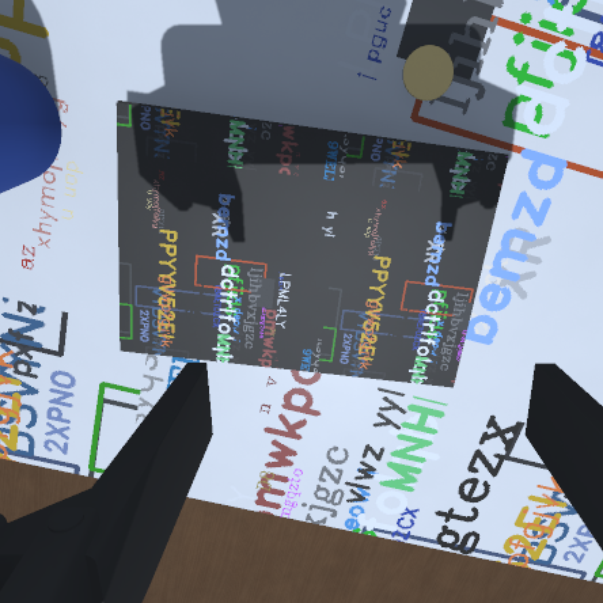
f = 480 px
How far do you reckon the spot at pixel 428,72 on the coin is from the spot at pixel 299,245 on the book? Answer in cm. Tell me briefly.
Somewhere around 9.8 centimetres.

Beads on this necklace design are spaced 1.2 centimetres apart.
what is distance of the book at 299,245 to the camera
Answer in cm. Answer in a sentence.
It's roughly 23.2 centimetres from the lens.

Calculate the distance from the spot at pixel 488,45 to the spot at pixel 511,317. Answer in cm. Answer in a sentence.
My estimate is 13.5 centimetres.

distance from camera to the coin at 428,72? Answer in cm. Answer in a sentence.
It's about 21.9 centimetres away.

